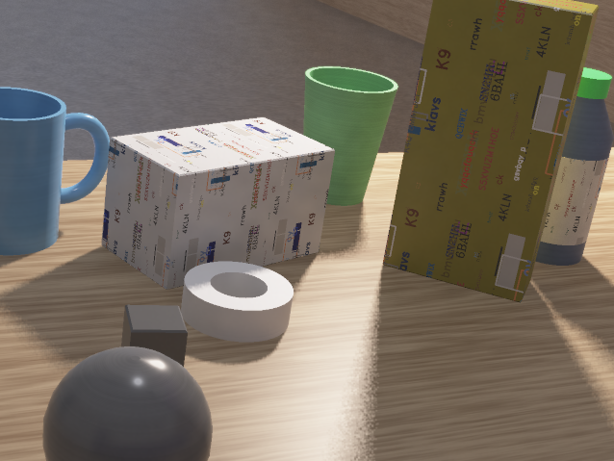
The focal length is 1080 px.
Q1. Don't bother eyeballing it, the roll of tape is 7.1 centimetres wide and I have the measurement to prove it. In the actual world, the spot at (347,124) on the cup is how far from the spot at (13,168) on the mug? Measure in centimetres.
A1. 30.2

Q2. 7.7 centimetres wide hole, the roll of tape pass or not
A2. yes

